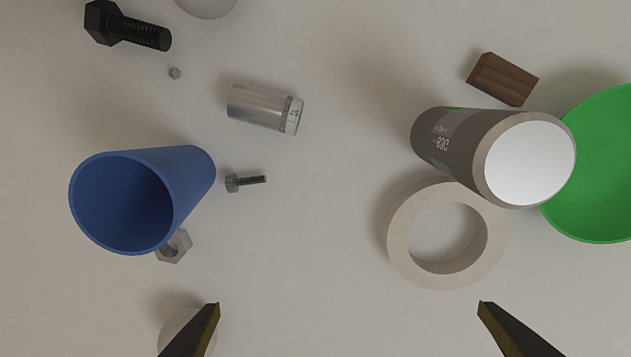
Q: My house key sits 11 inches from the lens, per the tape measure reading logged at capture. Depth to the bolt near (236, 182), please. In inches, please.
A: 11.5
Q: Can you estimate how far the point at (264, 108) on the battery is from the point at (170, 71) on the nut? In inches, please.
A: 4
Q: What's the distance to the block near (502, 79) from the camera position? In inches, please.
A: 10.1
